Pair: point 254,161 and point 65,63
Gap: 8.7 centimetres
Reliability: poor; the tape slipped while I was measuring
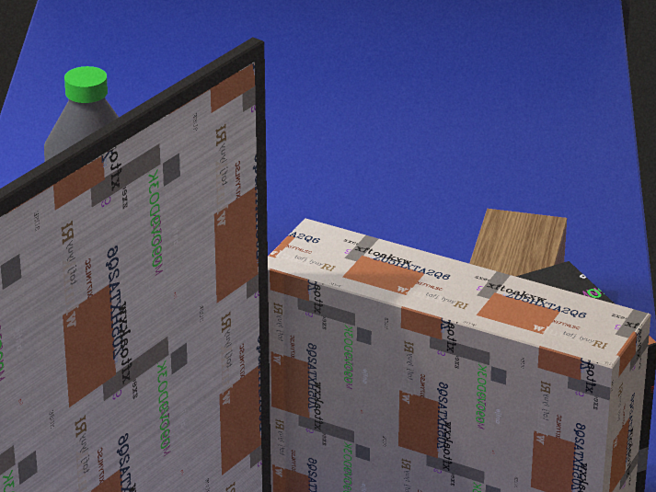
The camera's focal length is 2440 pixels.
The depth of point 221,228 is 129.4 centimetres.
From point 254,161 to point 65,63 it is 86.9 centimetres.
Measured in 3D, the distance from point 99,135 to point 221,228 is 12.9 centimetres.
